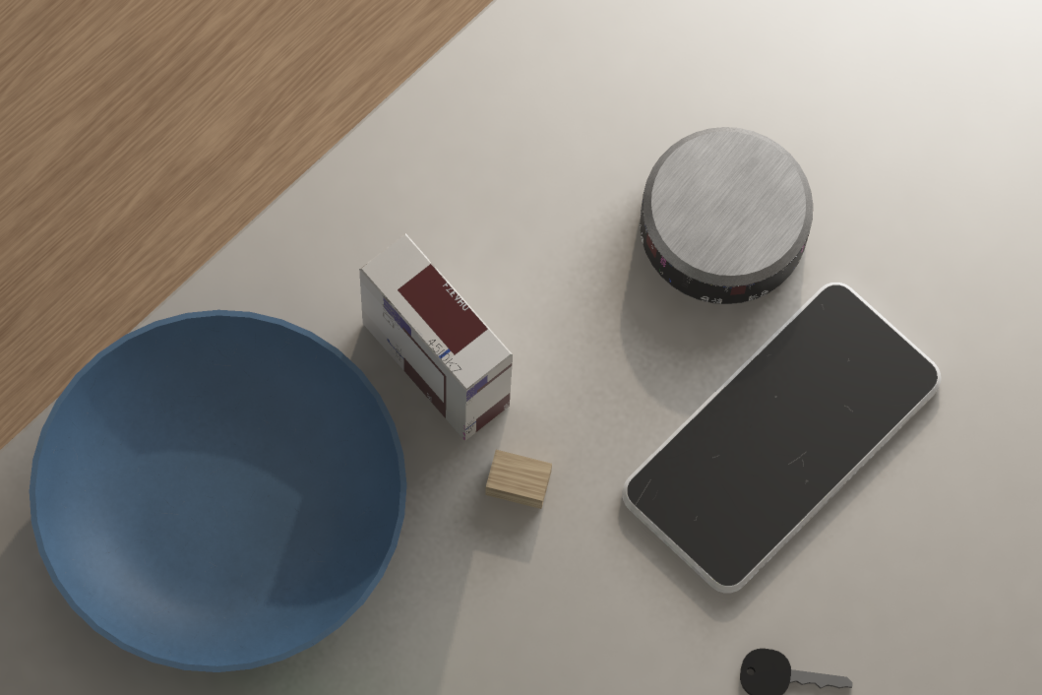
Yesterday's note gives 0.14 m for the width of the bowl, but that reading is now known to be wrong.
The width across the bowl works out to 0.18 m.
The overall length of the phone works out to 0.16 m.
